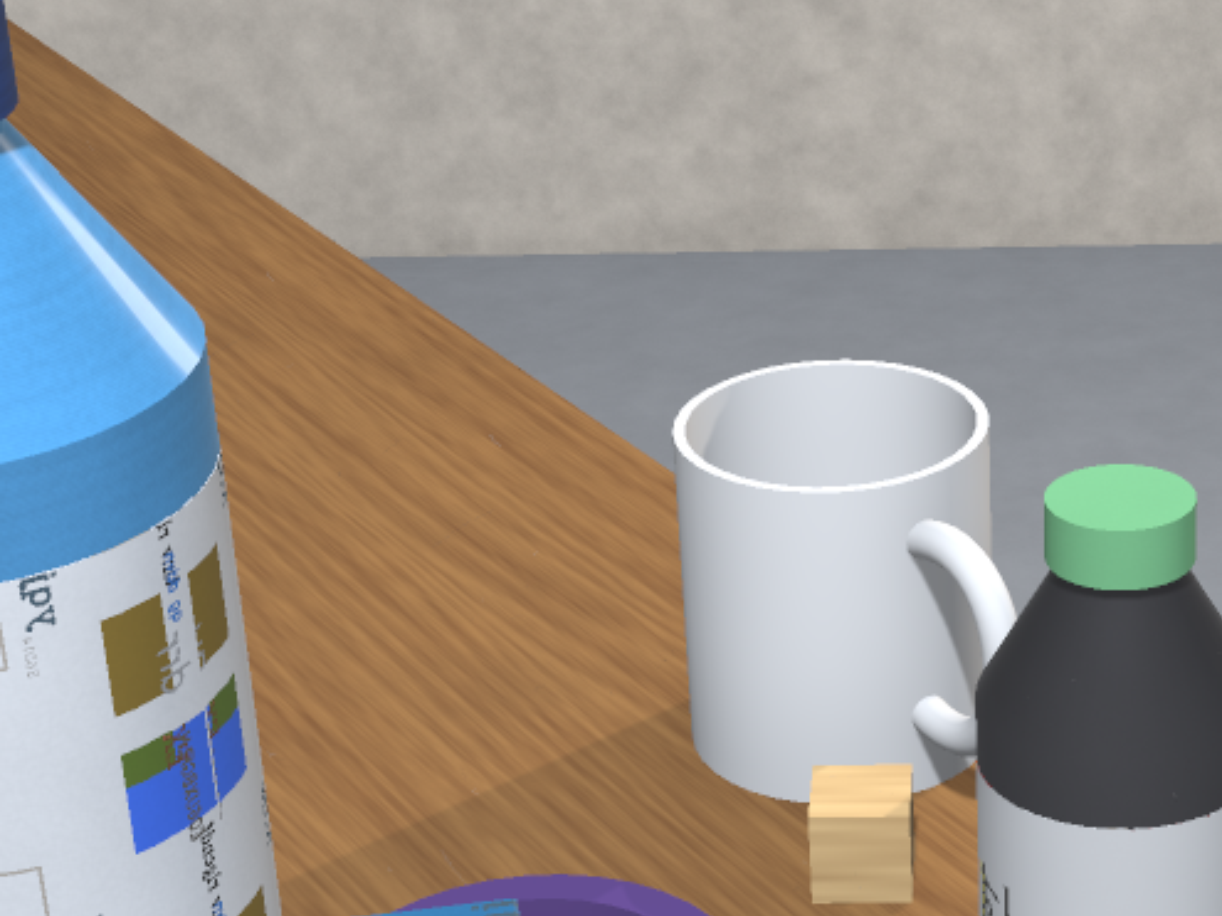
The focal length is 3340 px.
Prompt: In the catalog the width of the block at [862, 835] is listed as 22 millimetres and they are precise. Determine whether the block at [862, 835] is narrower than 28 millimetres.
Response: yes

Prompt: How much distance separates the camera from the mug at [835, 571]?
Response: That's 745 millimetres.

